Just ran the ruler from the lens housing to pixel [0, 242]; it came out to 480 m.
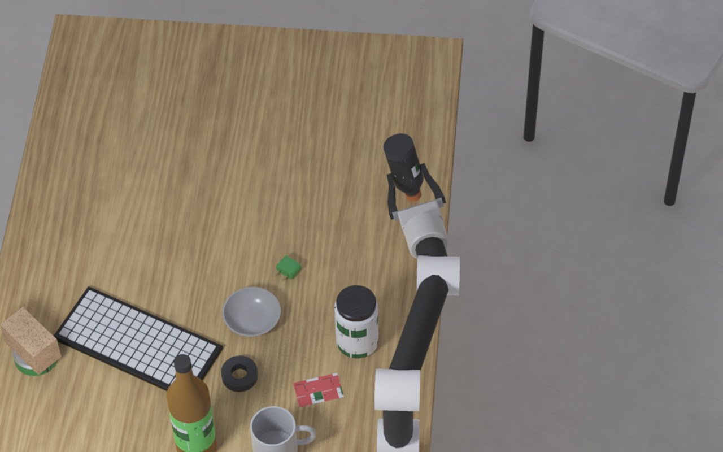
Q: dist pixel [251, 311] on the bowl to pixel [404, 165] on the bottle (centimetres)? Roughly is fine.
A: Approximately 46 cm.
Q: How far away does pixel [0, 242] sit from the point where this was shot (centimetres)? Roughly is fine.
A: 480 m can't be right. It looks like about 481 cm.
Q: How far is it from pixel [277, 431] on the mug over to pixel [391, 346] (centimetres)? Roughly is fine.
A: Approximately 28 cm.
